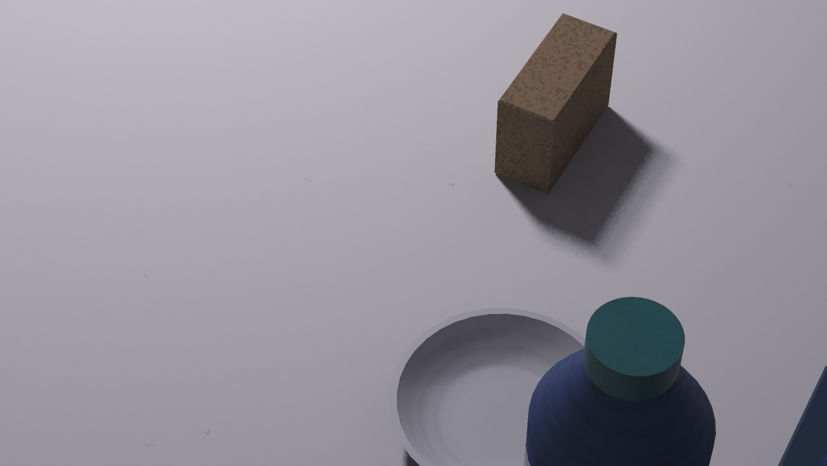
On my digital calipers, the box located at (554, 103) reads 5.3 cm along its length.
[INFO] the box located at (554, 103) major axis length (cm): 5.3
